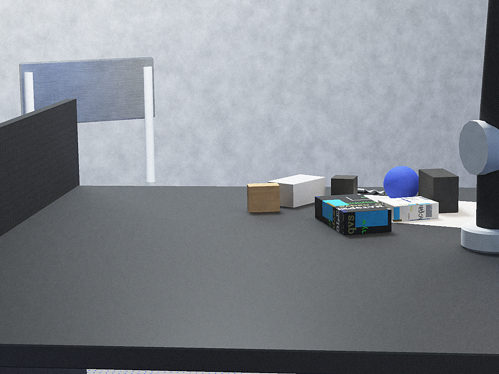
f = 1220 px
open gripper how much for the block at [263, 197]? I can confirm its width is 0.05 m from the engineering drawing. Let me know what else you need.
0.05 m.
